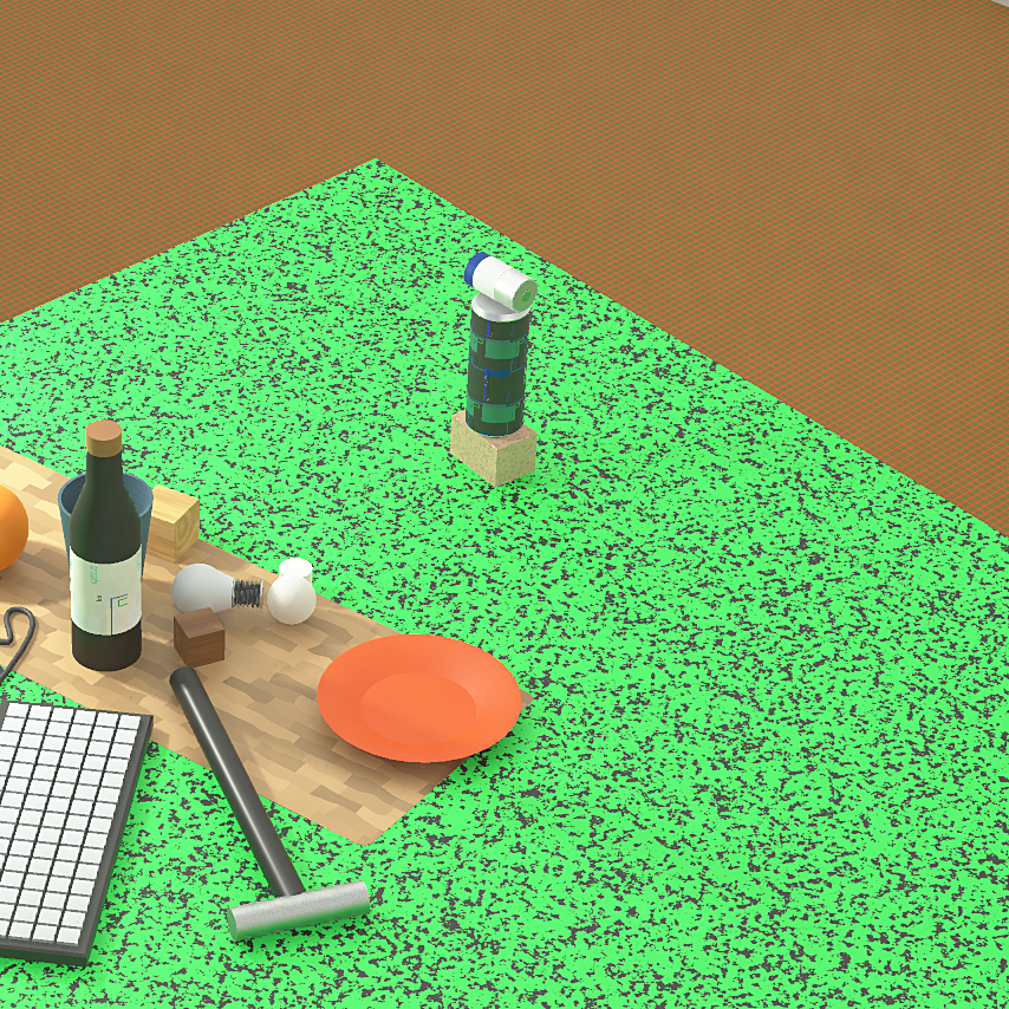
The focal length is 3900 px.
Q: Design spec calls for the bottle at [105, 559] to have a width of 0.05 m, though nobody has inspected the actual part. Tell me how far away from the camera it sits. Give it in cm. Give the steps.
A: Actual span ≈ 5.8 cm
Opposite edges: (70, 545), (140, 545)
Span in the image = 140 - 70 = 70 px
Distance = focal length * actual span / span in the image = 3900 * 5.8 / 70 = 323.1 cm
